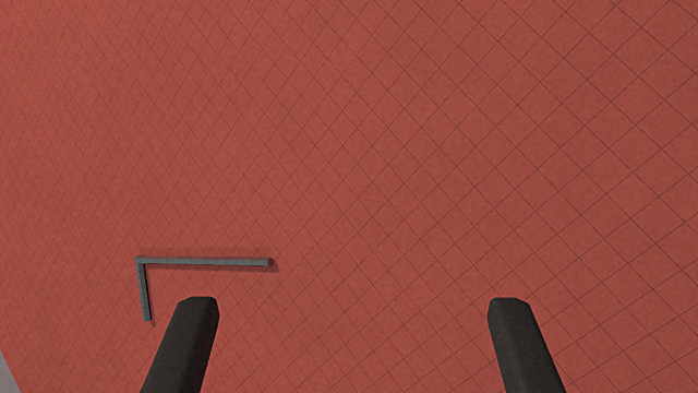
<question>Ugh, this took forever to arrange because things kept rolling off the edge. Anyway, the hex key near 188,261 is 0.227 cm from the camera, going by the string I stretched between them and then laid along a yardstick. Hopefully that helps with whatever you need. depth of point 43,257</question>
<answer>0.302 m</answer>
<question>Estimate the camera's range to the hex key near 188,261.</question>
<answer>That 0.227 cm doesn't fit this picture. I'd estimate 0.227 m.</answer>
